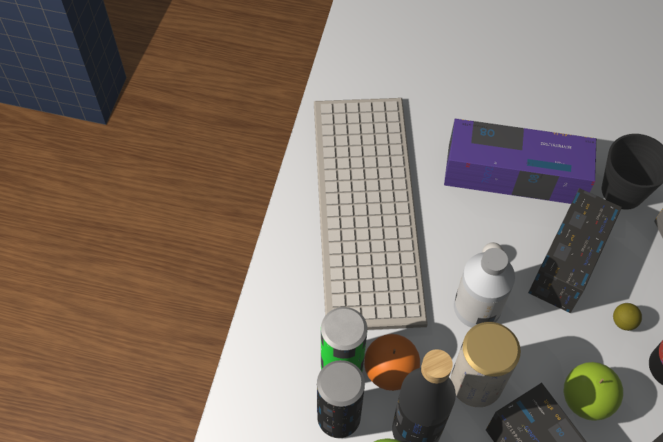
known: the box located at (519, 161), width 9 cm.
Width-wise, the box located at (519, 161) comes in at 9 cm.
